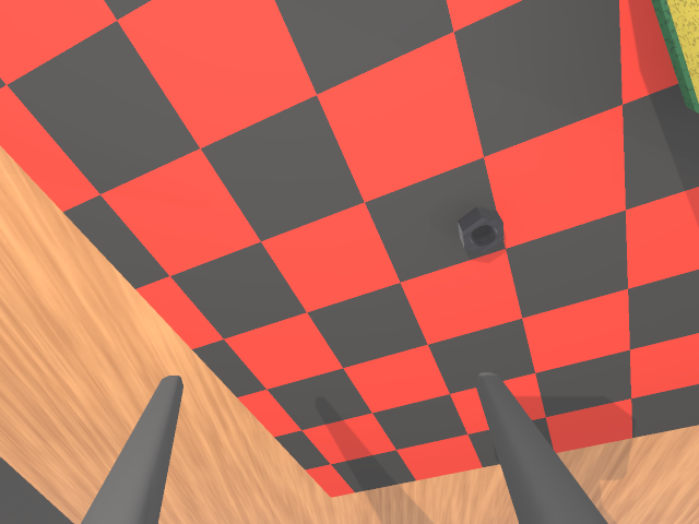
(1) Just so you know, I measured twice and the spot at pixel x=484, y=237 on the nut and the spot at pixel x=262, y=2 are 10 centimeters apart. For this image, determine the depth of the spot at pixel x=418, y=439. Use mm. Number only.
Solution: 247
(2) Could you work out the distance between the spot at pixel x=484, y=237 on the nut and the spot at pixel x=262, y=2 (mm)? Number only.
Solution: 100
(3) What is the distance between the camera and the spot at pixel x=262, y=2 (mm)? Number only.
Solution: 113
